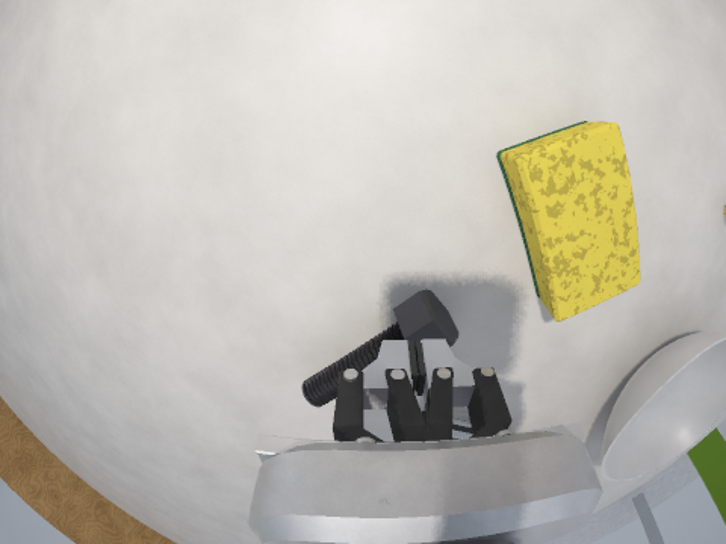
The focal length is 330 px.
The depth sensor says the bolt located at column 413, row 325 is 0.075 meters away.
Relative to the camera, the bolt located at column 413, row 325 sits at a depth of 0.075 meters.
